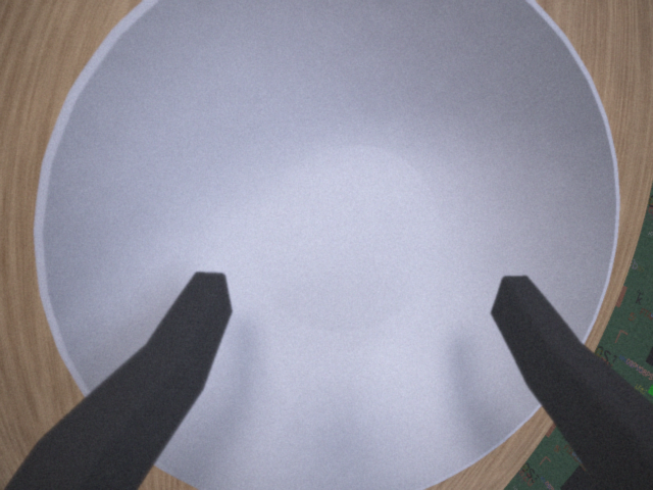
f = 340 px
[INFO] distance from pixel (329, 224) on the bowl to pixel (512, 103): 86mm.
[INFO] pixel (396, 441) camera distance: 131mm.
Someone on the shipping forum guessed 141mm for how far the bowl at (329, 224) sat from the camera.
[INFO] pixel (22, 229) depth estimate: 106mm.
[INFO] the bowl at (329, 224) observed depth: 130mm.
